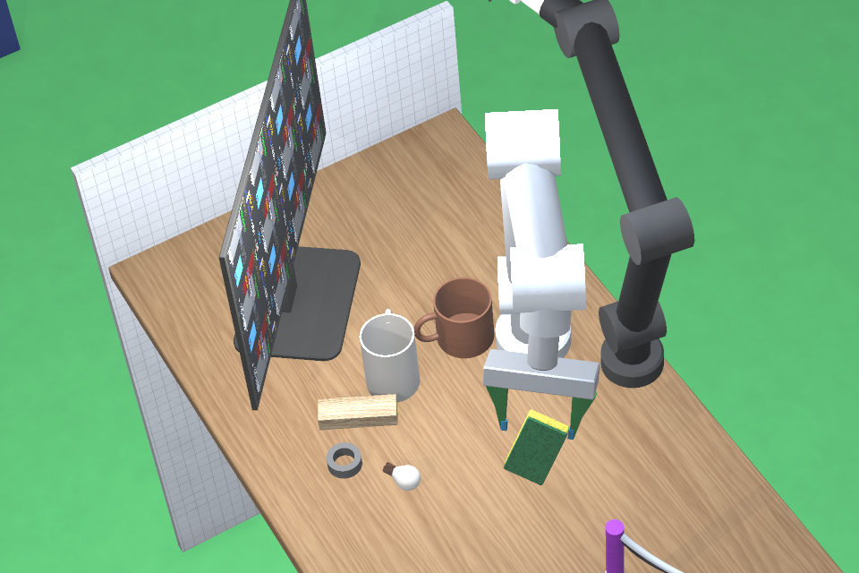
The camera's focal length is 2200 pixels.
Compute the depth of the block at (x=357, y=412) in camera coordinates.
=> About 328 cm.
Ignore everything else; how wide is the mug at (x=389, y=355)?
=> About 8 cm.
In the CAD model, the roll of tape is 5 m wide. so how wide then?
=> About 5 cm, going by the photo. Is 5 m a typo?
